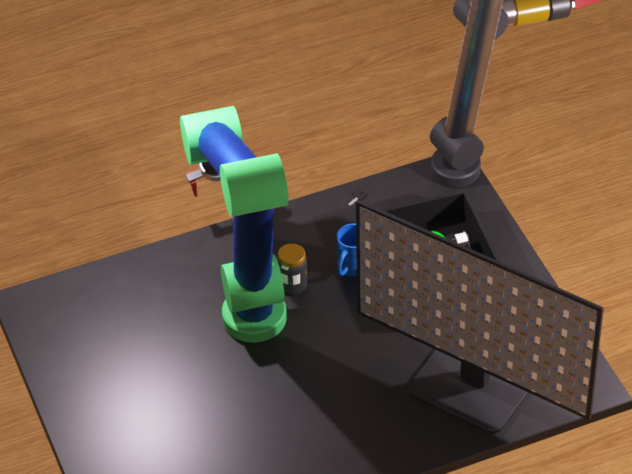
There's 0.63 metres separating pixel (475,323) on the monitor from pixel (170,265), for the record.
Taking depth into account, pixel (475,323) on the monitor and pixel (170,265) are 0.63 metres apart.
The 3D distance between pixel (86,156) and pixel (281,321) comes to 1.47 metres.
